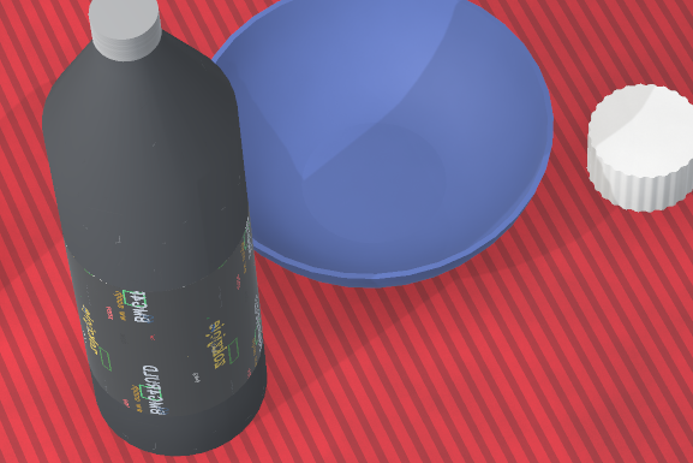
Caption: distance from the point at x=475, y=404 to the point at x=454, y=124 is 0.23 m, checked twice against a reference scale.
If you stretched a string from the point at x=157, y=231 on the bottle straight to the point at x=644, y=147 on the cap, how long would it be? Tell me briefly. Straight line: 0.46 m.
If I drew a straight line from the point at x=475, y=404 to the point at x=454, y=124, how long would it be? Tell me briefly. It's 0.23 m.
